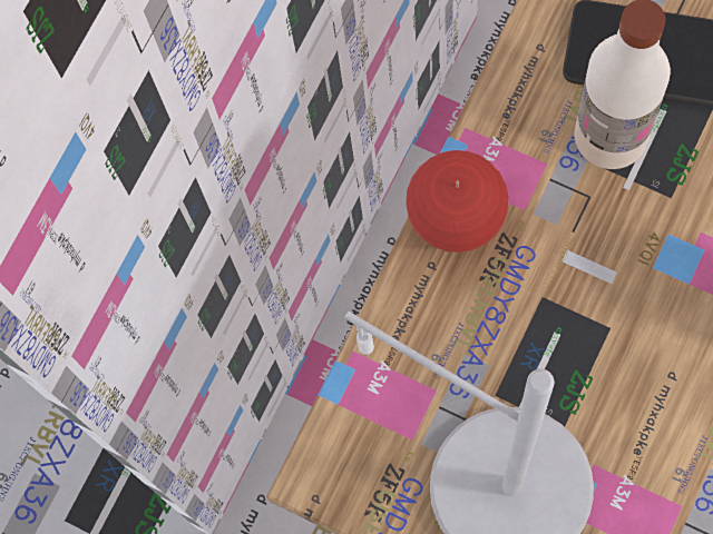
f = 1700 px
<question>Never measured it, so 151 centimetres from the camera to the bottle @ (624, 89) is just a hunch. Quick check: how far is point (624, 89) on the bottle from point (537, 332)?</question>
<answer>22 centimetres or so.</answer>
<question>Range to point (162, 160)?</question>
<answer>Around 125 centimetres.</answer>
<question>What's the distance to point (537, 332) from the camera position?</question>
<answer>135 centimetres, roughly.</answer>
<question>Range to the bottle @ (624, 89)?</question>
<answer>123 centimetres from the camera.</answer>
